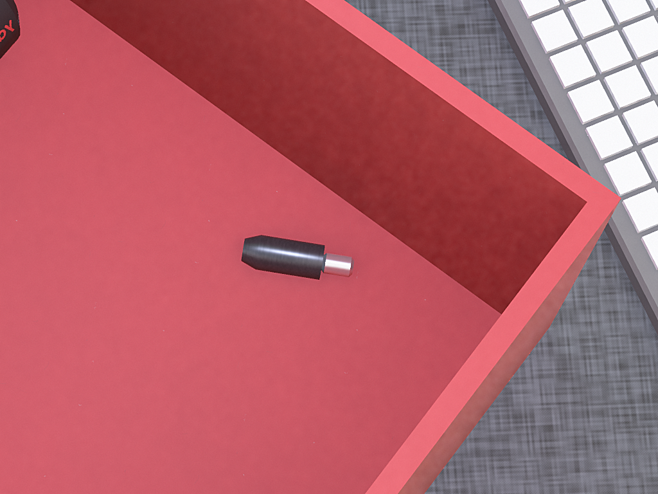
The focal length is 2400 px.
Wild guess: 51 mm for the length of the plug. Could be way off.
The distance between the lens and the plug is 1062 mm.
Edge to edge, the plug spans 15 mm.
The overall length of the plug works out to 49 mm.
